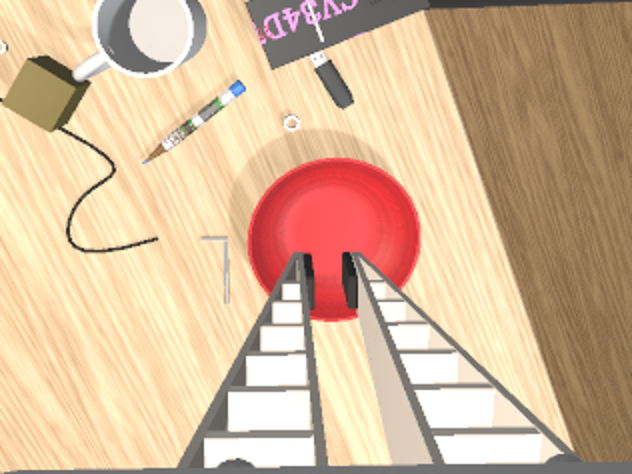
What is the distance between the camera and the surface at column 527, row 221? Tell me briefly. Approximately 141.2 cm.
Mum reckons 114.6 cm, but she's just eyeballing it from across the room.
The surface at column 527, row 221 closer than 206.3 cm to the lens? Yes.
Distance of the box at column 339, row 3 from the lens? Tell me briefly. Around 36.9 cm.
